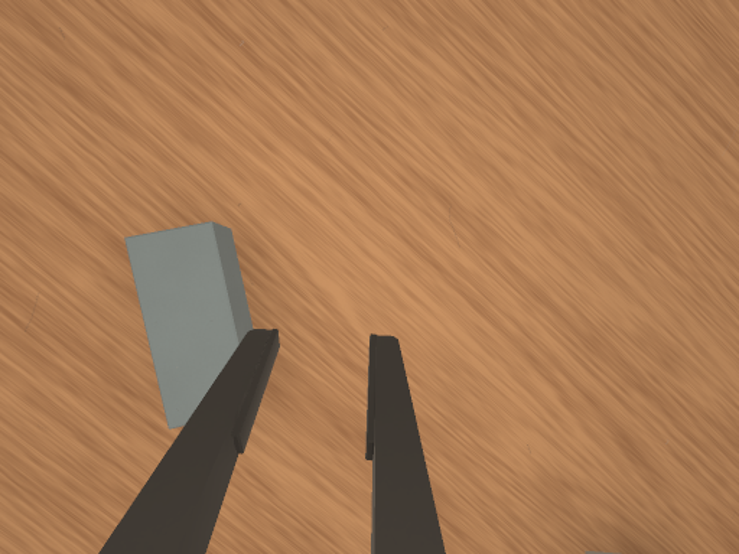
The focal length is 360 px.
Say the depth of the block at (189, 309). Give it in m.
The camera depth at the block at (189, 309) is 0.13 m.
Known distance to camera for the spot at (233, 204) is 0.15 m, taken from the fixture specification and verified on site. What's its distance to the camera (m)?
Relative to the camera, the spot at (233, 204) sits at a depth of 0.15 m.
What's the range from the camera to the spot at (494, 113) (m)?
Measured from the camera, the spot at (494, 113) is 0.16 m away.
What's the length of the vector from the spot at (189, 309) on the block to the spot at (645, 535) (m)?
The straight-line distance between the spot at (189, 309) on the block and the spot at (645, 535) is 0.23 m.
